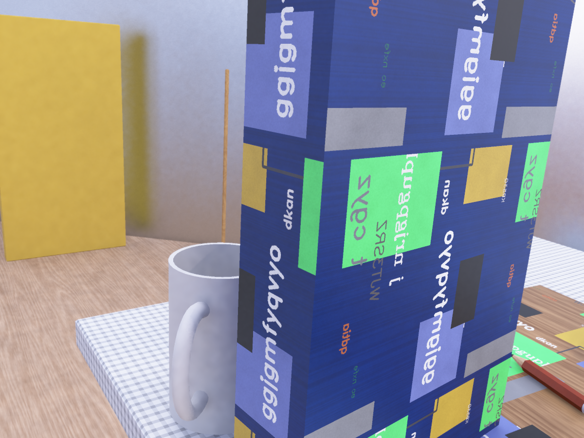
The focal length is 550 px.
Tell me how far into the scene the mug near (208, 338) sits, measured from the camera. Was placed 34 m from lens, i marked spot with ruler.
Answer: About 34 cm, going by the photo. Is 34 m a typo?
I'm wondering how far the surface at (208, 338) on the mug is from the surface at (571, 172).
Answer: 259 cm.
